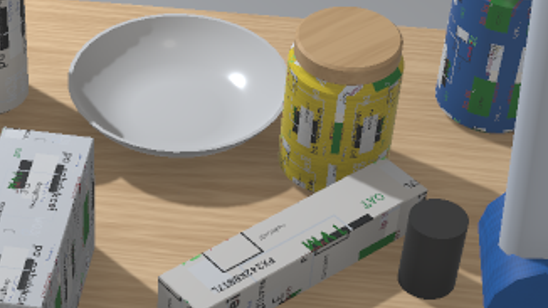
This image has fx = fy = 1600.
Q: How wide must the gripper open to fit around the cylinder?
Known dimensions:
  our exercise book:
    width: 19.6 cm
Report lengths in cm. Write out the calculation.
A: Depth ~ 106.2 cm
Edges: (404, 243), (460, 254)
Span in the image = sqrt((460 - 404)**2 + (254 - 243)**2) = 57 px
Physical span = depth * span in the image / focal length = 106.2 * 57 / 1600 = 3.8 cm
